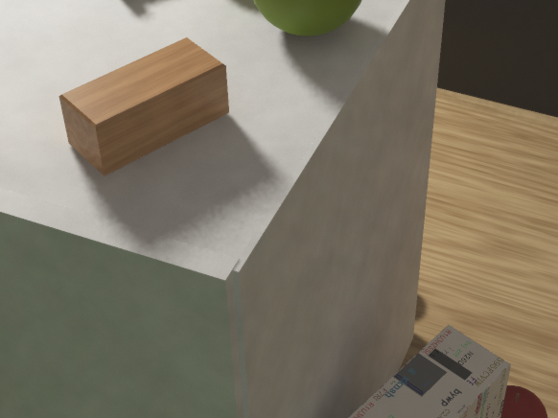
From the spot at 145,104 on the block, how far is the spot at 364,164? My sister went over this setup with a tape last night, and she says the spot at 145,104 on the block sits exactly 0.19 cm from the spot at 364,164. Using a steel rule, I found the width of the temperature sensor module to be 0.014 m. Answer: It looks closer to 0.187 m, so I'd double-check that 0.19 cm.
